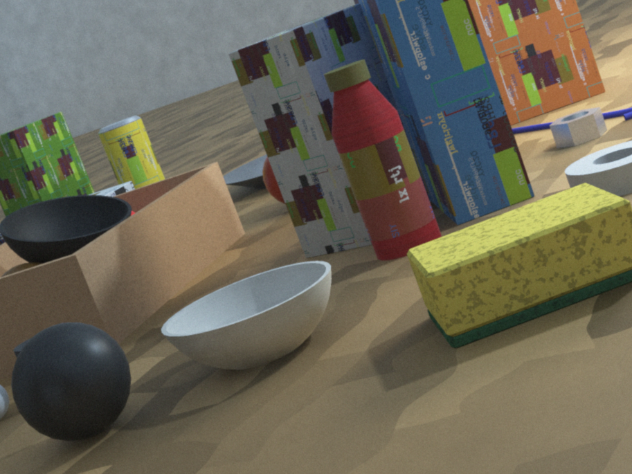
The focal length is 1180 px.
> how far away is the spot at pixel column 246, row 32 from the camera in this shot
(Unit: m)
~4.637 metres
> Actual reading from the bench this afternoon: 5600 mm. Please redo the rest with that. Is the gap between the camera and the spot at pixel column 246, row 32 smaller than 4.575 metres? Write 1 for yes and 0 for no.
0
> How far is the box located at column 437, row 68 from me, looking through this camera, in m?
~1.001 metres
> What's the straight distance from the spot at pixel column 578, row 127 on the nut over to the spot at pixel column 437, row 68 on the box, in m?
~0.234 metres
